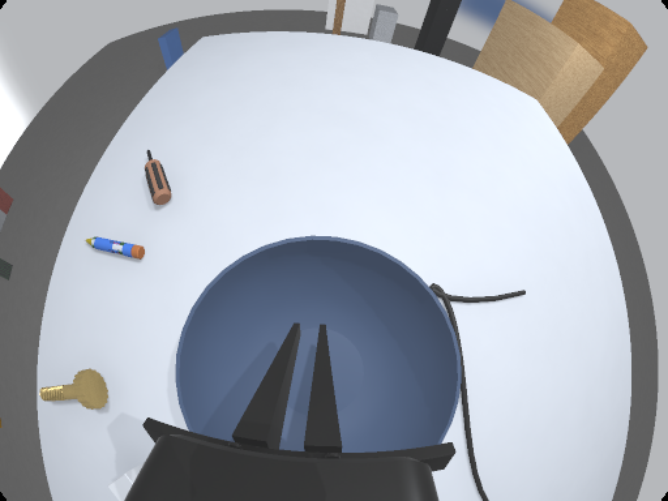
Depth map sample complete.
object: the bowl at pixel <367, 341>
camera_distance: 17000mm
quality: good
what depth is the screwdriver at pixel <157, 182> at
around 220mm
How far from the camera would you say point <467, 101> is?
around 395mm
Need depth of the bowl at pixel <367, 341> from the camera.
Roughly 202mm. The 17000mm figure must have the wrong number or unit.
